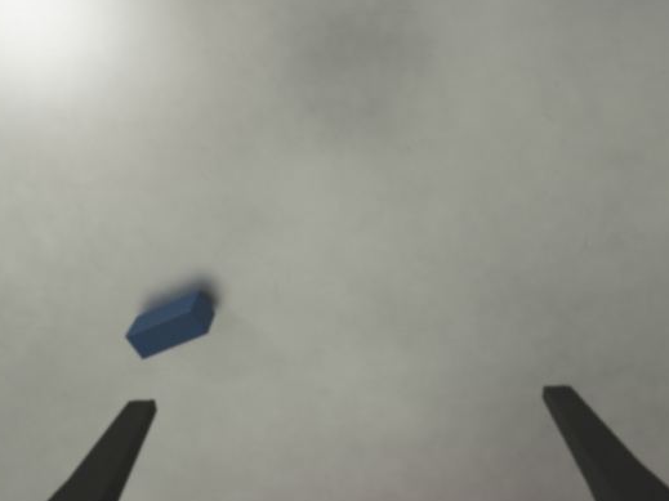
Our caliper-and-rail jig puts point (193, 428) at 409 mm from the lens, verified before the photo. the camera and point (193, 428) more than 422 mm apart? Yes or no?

No.

